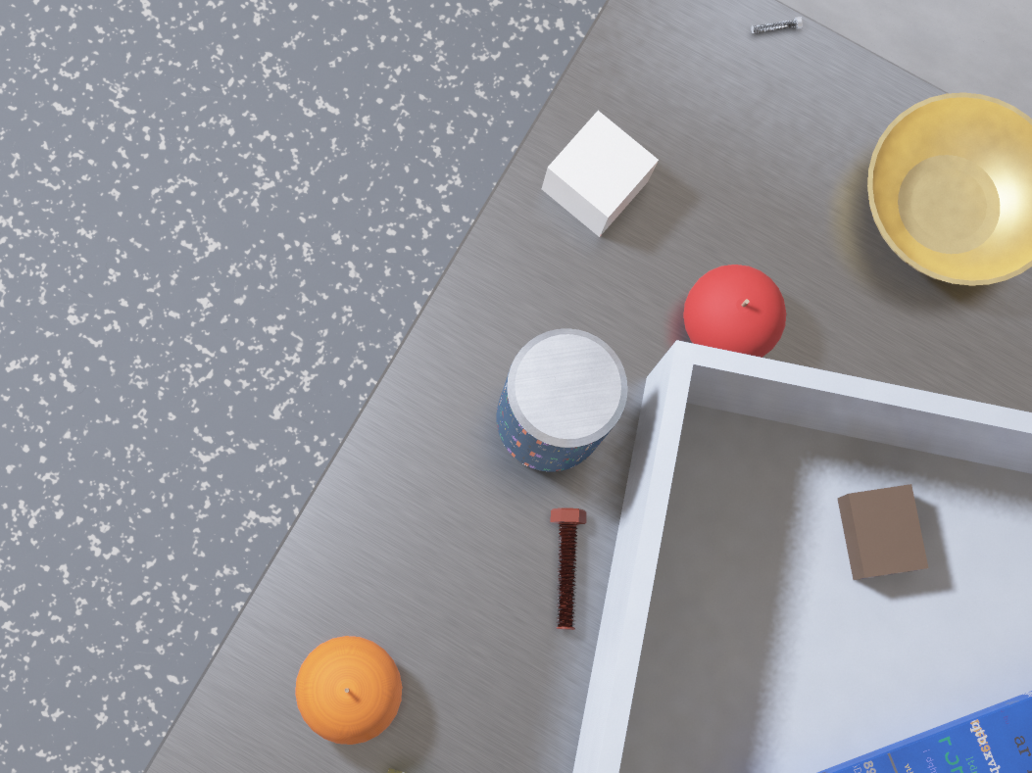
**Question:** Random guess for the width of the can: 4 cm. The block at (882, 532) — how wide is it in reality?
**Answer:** 4.4 cm

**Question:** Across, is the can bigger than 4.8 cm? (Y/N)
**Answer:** Y

